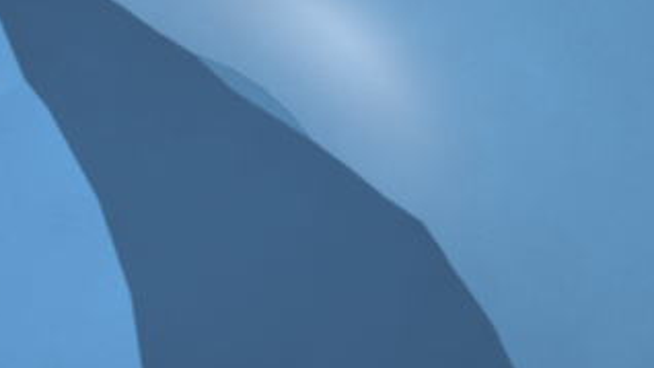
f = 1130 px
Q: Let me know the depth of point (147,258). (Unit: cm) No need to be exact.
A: 21 cm.
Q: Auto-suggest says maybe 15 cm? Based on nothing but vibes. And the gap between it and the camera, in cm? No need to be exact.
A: 21 cm.
